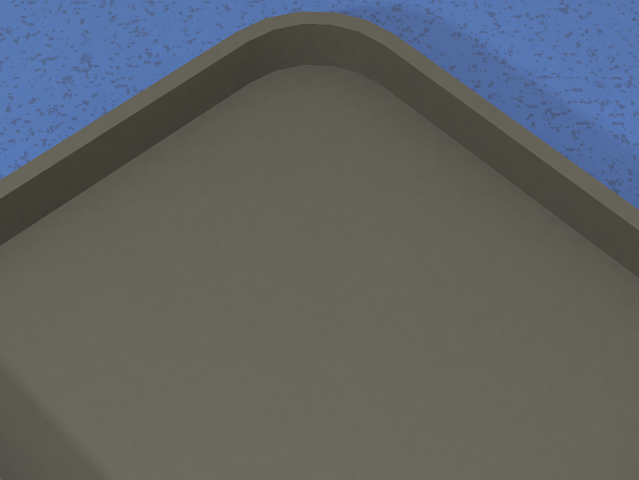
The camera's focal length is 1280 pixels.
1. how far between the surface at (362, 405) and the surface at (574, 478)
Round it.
0.05 metres.
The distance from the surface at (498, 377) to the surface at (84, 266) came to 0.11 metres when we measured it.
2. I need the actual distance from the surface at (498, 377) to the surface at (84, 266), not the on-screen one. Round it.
0.11 metres.
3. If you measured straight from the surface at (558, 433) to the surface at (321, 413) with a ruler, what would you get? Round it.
0.06 metres.
